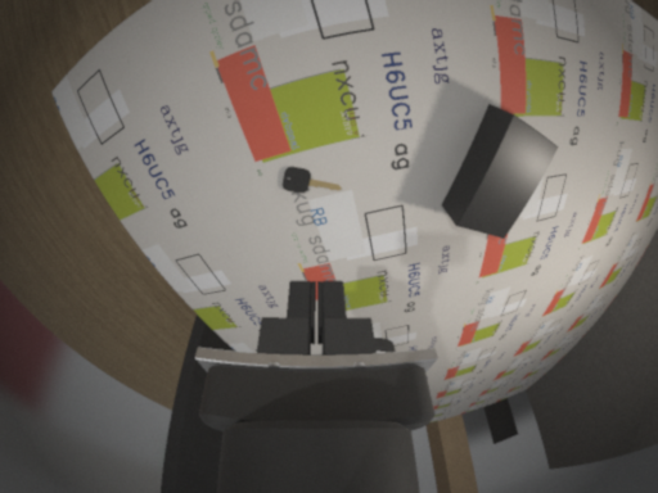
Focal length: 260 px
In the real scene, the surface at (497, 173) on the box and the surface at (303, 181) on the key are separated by 166 millimeters, point to point.
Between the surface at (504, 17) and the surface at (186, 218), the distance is 351 millimeters.
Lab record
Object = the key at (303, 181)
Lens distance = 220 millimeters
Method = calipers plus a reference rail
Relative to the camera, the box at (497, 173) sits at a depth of 181 millimeters.
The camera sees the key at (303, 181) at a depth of 220 millimeters.
